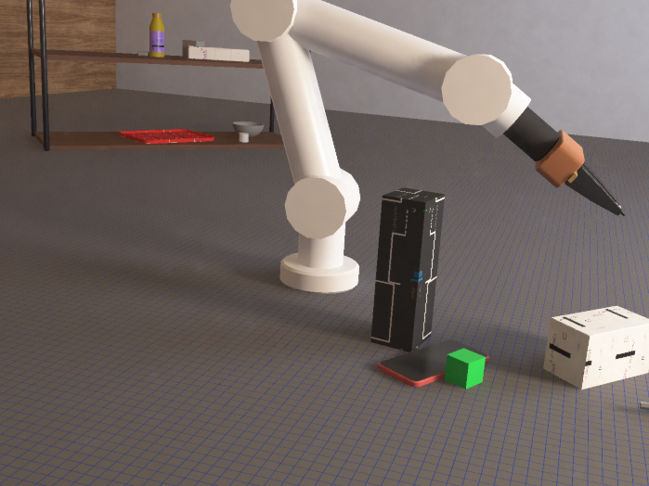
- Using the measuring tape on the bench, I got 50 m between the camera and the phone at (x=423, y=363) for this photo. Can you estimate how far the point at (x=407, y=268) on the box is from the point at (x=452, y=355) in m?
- 0.134 m
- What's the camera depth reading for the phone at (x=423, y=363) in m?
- Roughly 0.998 m. The 50 m figure must have the wrong number or unit.
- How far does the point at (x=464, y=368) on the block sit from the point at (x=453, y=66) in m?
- 0.44 m
